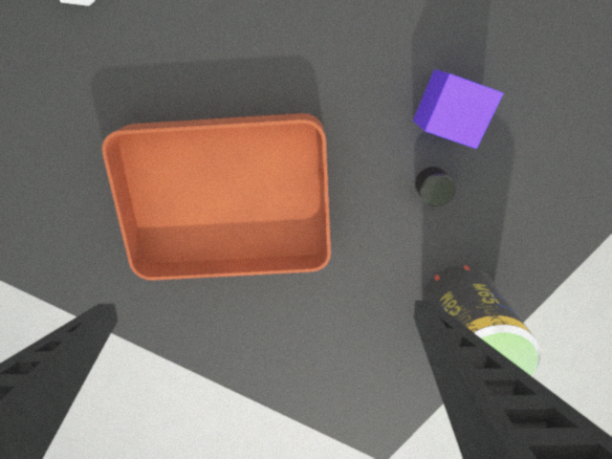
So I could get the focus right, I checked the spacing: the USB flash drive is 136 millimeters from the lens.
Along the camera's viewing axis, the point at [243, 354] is 509 millimeters out.
